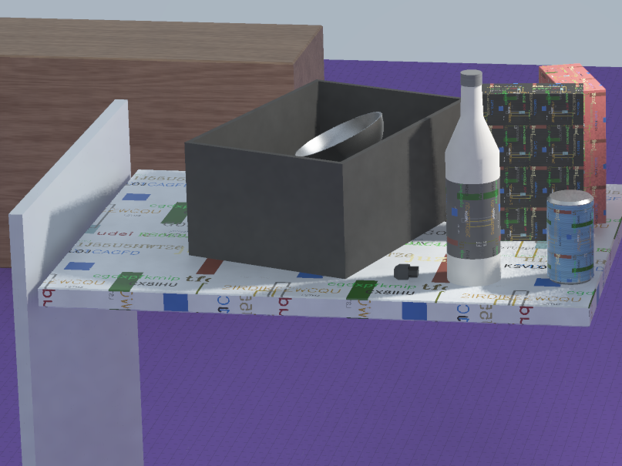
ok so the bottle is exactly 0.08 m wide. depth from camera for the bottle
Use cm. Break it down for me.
Real span = 8.0 cm (given)
Endpoints: (445, 178), (499, 177)
Span in pixels = sqrt((499 - 445)**2 + (178 - 177)**2) = 54 px
Focal length ~ 3500 px
Depth = focal length * real span / span in pixels = 3500 * 8.0 / 54 = 518.5 cm
